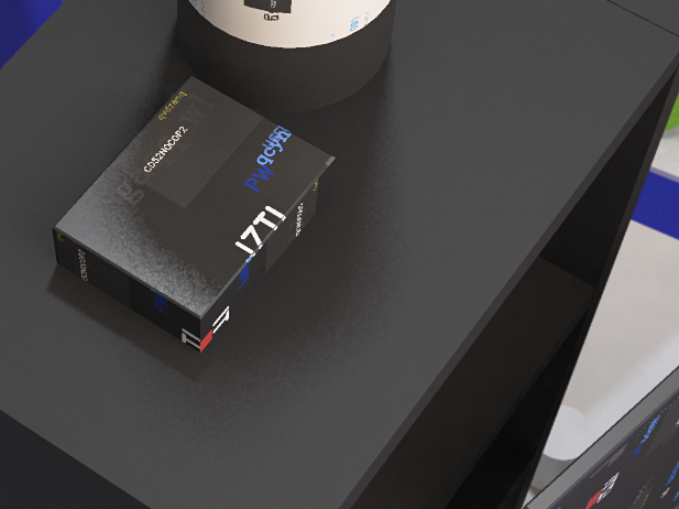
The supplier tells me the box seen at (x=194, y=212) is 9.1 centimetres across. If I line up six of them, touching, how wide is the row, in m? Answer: 0.546
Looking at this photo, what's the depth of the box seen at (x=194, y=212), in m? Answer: 0.665
